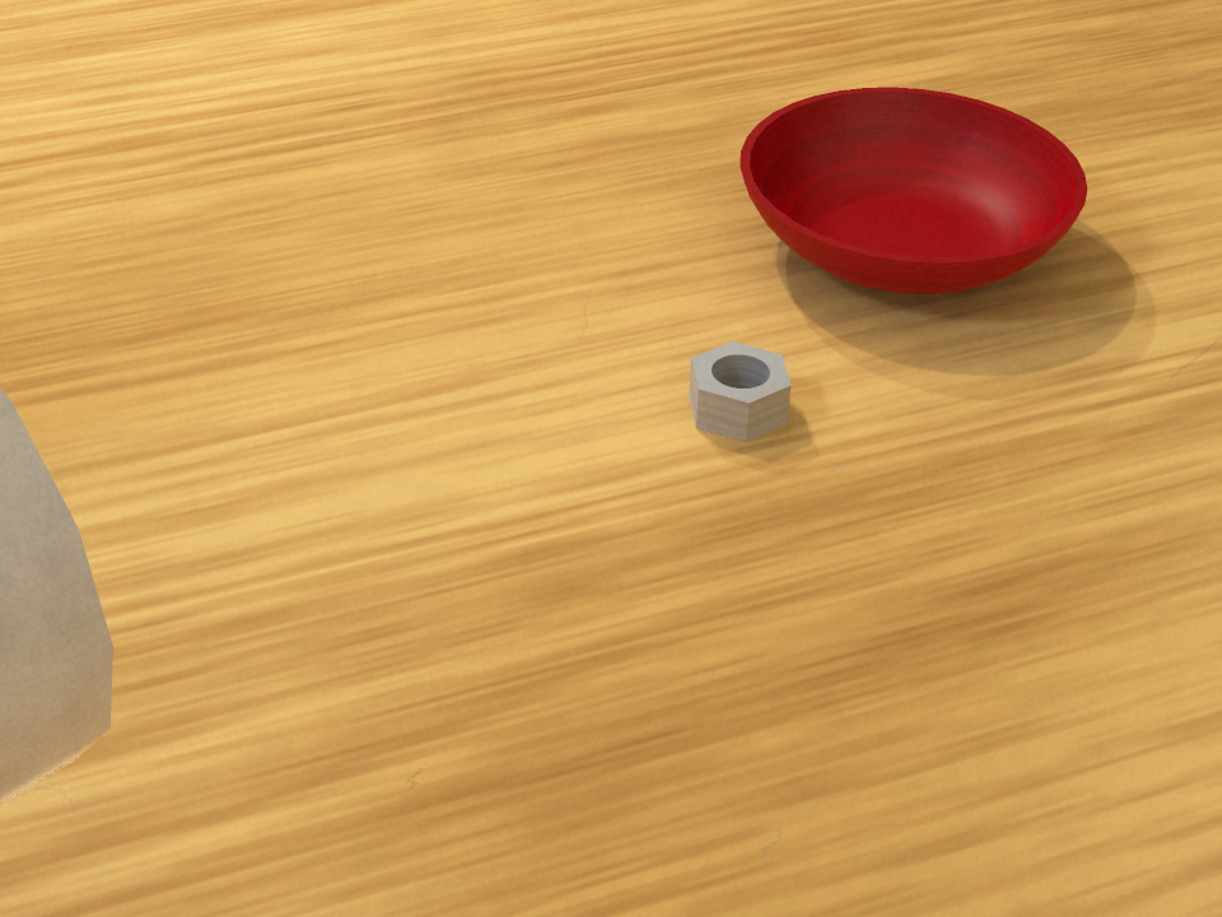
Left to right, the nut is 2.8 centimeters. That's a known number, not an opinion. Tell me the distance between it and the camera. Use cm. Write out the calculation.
Actual size = 2.8 cm, as given
Endpoints: (690, 386), (790, 396)
Size in pixels = √((790 - 690)² + (396 - 386)²) = 100 px
Focal length ≈ 2190 px
Distance from the camera = focal length × actual size / size in pixels = 2190 × 2.8 / 100 = 61.3 cm
